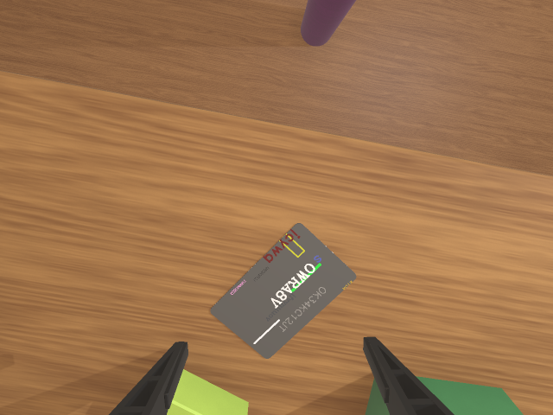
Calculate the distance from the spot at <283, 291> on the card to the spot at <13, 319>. 18.3 centimetres.
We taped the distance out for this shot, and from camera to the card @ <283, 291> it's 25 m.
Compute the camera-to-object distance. It looks closer to 24.8 centimetres, so I'd double-check that 25 m.
